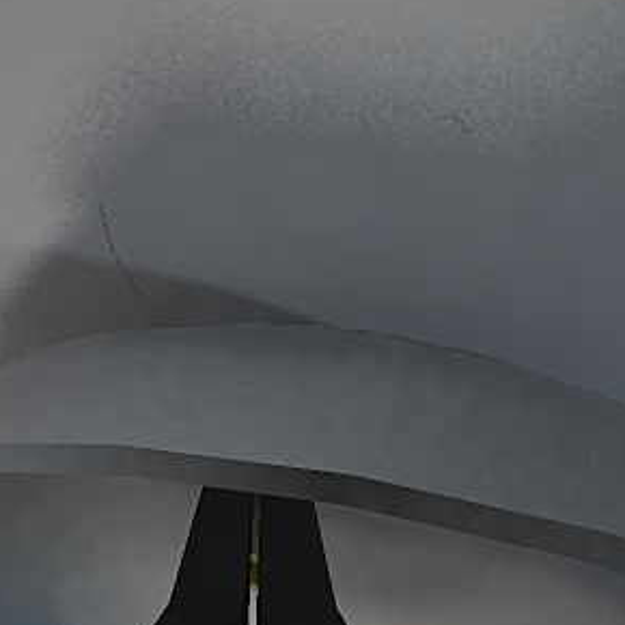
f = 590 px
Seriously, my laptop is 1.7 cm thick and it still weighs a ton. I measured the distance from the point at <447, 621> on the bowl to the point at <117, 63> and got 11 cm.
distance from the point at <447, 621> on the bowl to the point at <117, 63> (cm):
11
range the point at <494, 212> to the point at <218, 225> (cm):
3
